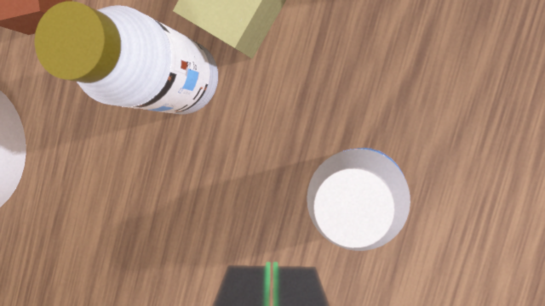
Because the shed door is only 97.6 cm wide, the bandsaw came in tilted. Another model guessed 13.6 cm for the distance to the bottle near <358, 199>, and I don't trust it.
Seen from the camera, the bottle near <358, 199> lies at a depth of 19.4 cm.
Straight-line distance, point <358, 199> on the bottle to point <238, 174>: 11.9 cm.
